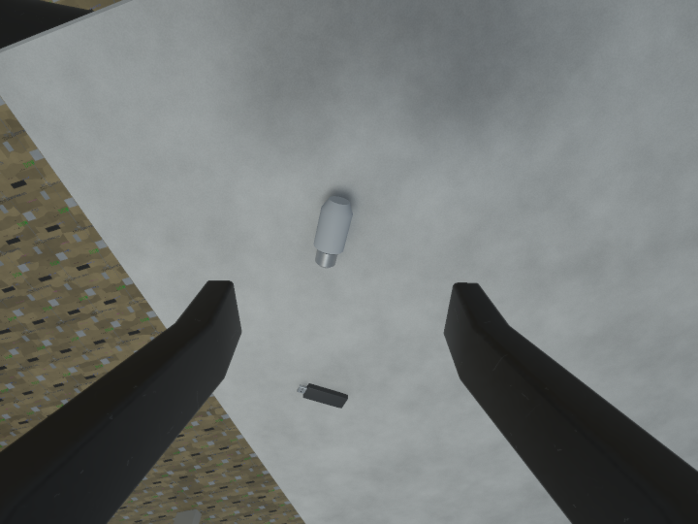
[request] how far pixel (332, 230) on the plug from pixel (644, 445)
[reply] 0.179 m
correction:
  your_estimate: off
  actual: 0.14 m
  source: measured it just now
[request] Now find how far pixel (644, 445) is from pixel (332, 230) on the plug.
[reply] 0.14 m
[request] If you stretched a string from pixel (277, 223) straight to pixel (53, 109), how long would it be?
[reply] 0.109 m
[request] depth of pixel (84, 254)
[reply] 1.012 m
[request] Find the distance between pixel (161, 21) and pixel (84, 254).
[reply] 1.1 m
